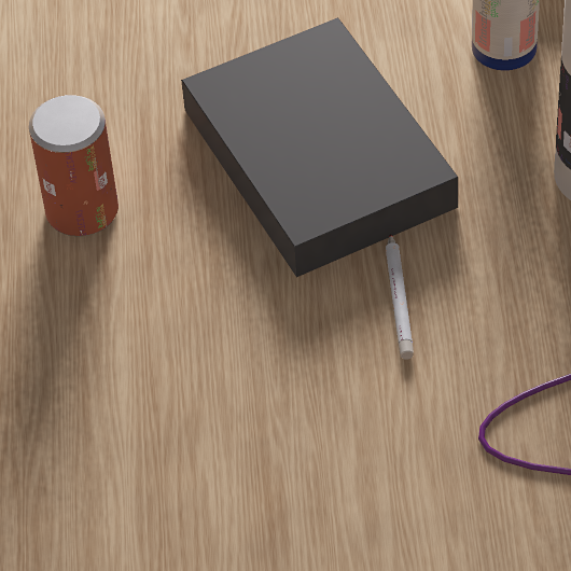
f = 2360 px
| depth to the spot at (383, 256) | 2.1 metres. |
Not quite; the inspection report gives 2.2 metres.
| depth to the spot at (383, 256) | 2.2 metres. |
